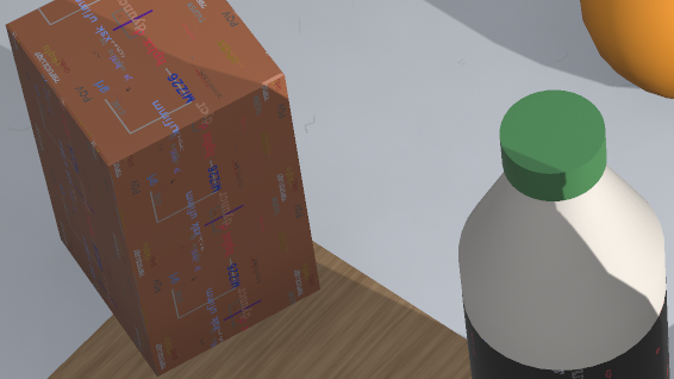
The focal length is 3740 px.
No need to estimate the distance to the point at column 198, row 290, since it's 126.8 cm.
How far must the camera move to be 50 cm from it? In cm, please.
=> 76.8 cm
